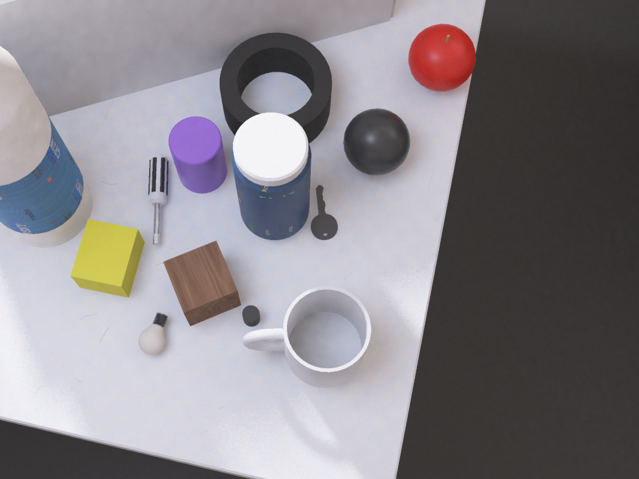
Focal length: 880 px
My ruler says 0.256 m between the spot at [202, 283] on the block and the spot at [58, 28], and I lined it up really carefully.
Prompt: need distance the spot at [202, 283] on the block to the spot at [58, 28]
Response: 0.256 m

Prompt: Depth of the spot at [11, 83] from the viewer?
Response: 0.633 m

